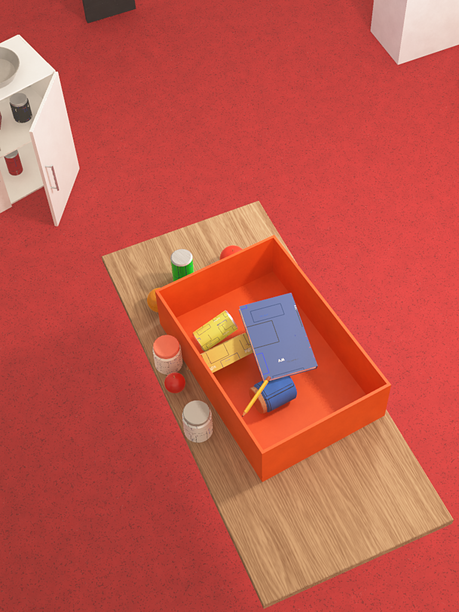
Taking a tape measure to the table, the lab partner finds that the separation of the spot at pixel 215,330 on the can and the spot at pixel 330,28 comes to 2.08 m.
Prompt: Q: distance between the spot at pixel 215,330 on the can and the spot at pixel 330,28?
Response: 2.08 m.

